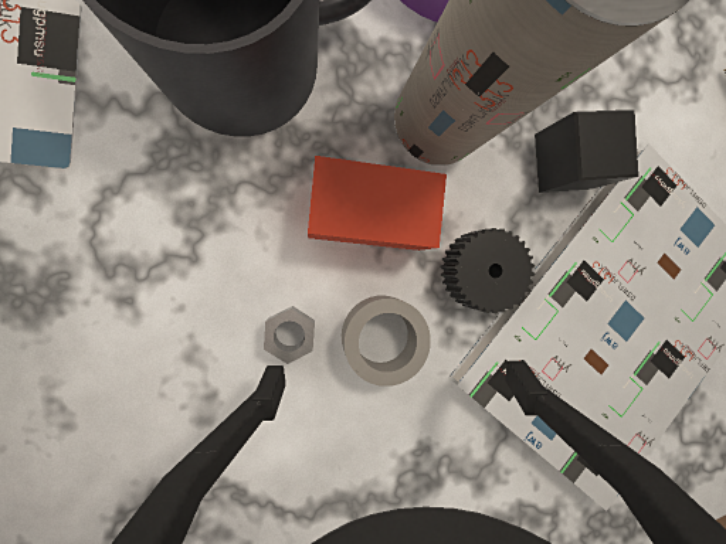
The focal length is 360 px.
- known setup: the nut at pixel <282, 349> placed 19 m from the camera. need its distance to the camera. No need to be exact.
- About 19 centimeters, going by the photo. Is 19 m a typo?
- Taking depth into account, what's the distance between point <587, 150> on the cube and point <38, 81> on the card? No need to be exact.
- 28 centimeters
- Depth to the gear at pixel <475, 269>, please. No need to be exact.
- 20 centimeters
